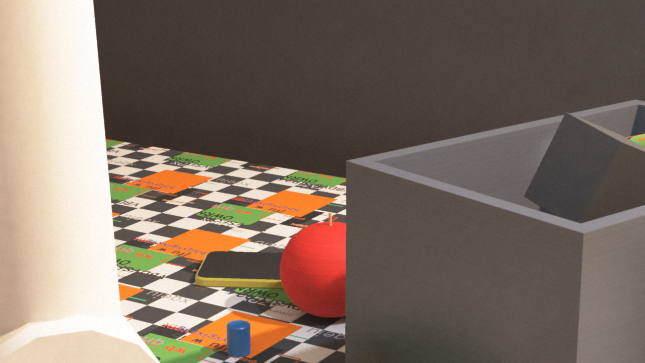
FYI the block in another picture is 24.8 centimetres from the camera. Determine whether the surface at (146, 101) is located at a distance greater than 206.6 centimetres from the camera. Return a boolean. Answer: False
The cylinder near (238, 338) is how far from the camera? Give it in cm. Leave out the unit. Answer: 99.1
